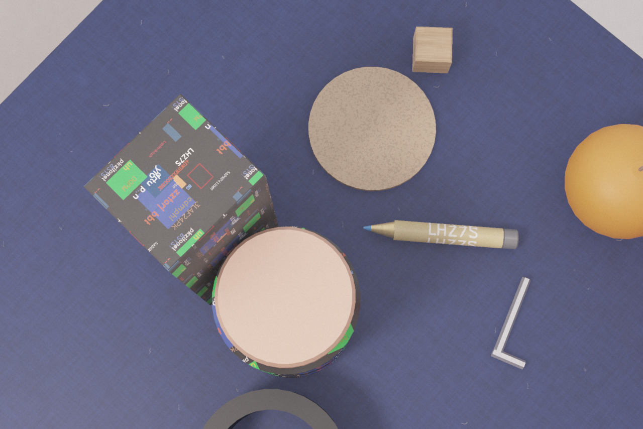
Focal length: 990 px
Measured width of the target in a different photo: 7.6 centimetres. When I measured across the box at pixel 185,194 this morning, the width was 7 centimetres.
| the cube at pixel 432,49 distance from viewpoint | 70 centimetres |
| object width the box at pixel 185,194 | 7 centimetres |
